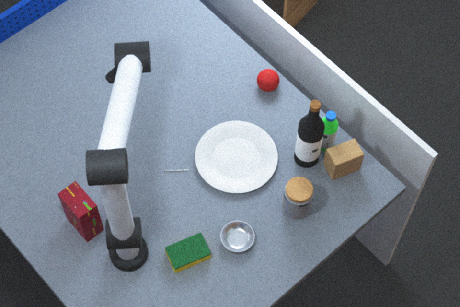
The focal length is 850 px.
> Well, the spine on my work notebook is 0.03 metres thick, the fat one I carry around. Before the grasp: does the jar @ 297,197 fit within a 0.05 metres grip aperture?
No.
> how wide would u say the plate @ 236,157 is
Around 0.25 metres.
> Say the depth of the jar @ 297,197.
Around 2.4 metres.
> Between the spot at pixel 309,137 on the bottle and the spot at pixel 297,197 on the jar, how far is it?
Around 0.18 metres.
